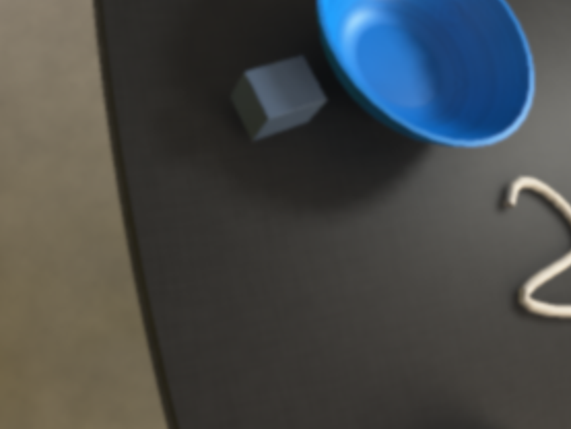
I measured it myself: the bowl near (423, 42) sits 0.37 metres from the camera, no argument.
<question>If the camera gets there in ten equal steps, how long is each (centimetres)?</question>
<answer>3.7</answer>
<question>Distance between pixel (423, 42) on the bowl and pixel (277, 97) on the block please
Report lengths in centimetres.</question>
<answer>13.3</answer>
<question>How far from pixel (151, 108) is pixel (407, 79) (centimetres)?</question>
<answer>15.6</answer>
